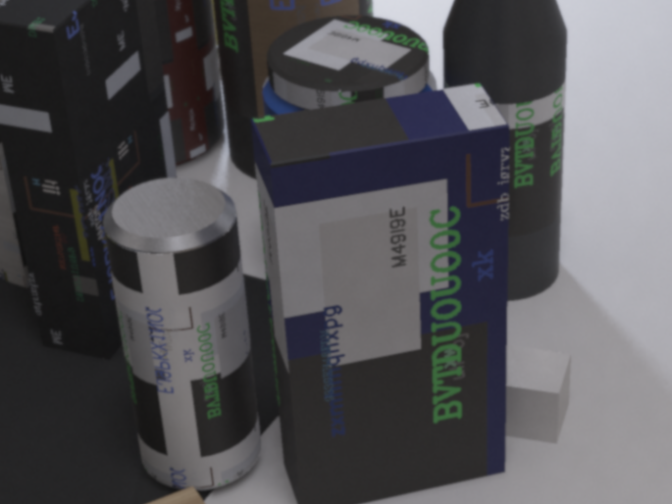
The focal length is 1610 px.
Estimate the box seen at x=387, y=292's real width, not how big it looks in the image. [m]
0.097m.
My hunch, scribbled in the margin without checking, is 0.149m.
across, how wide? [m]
0.097m.
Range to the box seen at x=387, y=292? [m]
0.643m.
